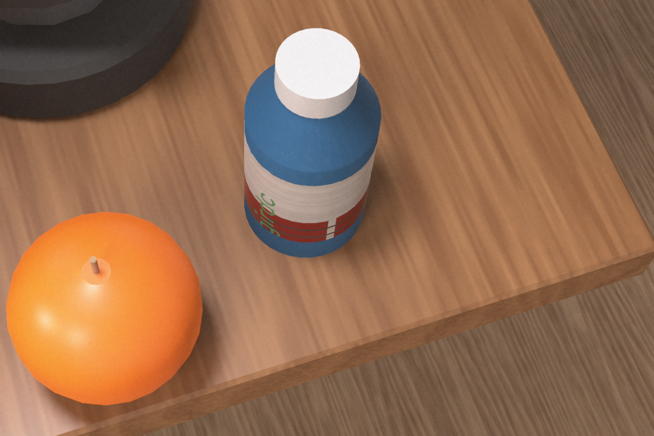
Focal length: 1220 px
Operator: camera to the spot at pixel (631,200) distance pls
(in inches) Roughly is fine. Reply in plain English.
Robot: The range from the camera to the spot at pixel (631,200) is 21 inches.
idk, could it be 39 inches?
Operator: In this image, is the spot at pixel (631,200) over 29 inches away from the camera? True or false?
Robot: False
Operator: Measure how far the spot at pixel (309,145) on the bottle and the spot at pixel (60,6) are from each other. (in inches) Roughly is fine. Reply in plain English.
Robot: The distance from the spot at pixel (309,145) on the bottle to the spot at pixel (60,6) is 6 inches.
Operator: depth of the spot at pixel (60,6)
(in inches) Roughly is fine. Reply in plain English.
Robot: The scene depth at the spot at pixel (60,6) is 20 inches.
